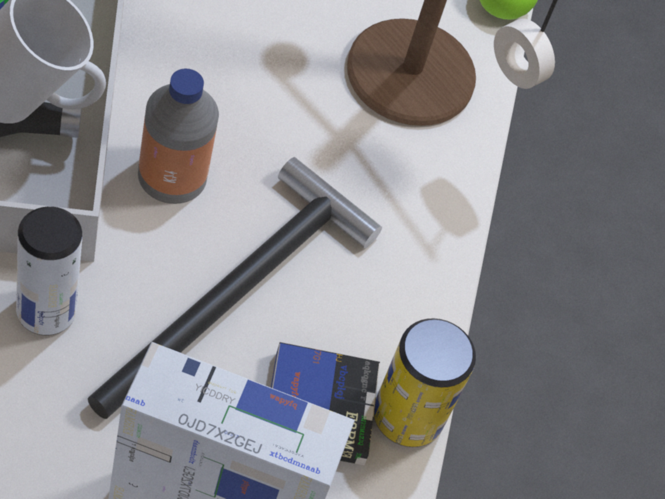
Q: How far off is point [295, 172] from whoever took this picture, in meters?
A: 1.56 m.
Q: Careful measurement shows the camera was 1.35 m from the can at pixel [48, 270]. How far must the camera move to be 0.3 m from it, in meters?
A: 1.05 m.
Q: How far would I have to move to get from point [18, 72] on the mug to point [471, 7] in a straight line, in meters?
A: 0.54 m.
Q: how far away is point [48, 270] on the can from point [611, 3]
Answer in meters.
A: 1.62 m.
